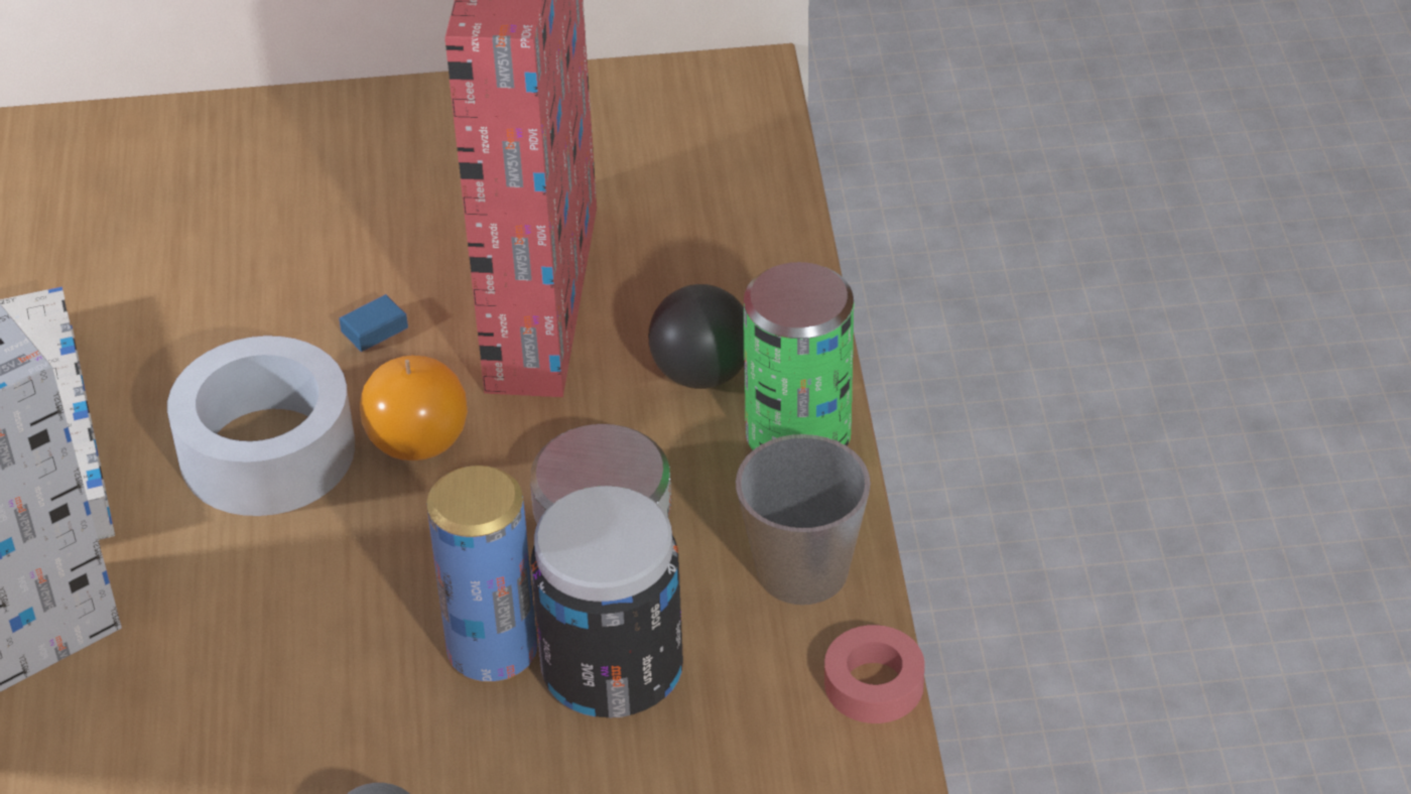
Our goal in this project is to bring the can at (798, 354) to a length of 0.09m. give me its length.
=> Approx. 0.1m.
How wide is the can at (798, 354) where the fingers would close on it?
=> Approx. 0.06m.
